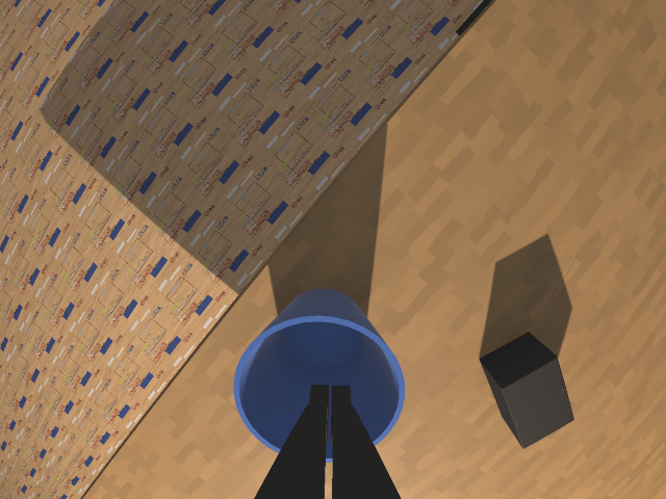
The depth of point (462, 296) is 30 centimeters.
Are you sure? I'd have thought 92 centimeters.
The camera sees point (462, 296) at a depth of 30 centimeters.
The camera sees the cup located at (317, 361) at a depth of 30 centimeters.
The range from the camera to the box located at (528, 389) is 26 centimeters.
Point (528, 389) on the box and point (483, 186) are 14 centimeters apart.
